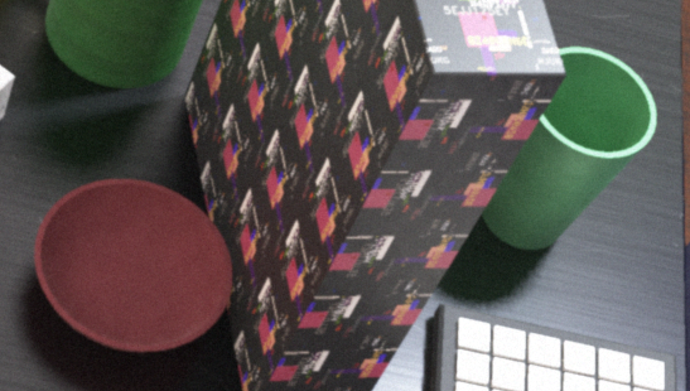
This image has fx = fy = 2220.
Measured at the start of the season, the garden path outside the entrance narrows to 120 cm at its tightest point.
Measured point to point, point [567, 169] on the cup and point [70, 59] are 26.7 cm apart.
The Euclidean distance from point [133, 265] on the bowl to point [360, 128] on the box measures 21.7 cm.
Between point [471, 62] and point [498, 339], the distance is 29.5 cm.
